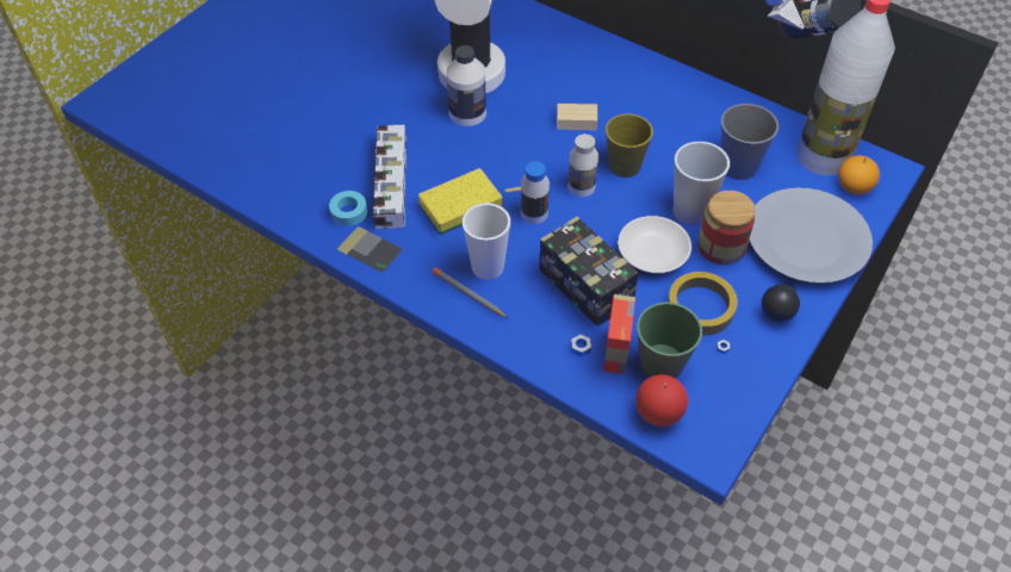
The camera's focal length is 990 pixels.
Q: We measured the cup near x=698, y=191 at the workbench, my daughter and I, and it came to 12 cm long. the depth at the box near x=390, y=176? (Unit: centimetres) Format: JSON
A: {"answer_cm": 149}
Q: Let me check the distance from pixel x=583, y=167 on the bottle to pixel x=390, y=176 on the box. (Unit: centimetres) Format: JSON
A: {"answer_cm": 29}
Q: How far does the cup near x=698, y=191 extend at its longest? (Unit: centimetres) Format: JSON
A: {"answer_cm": 12}
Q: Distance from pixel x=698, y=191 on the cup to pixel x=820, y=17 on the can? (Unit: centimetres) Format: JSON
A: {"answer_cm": 31}
